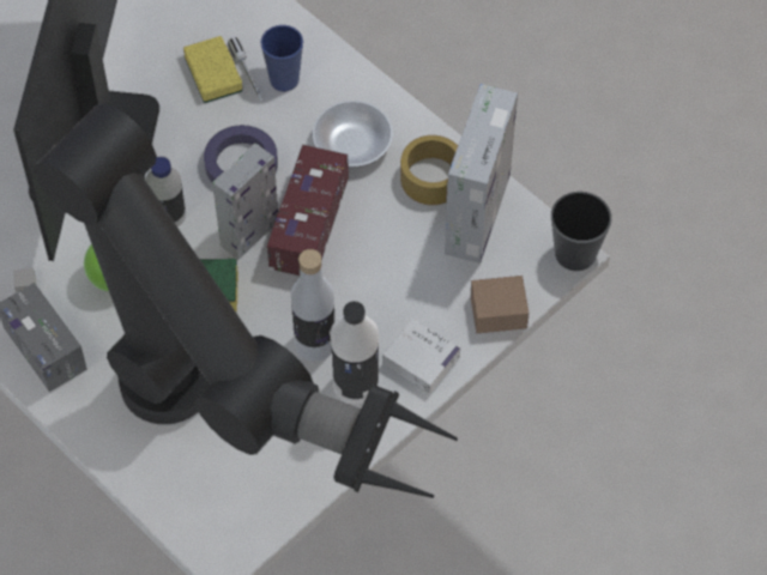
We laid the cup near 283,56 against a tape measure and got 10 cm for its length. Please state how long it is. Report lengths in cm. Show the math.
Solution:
Actual size ≈ 10.0 cm (given)
No estimate is needed, so the answer is 10.0 cm.
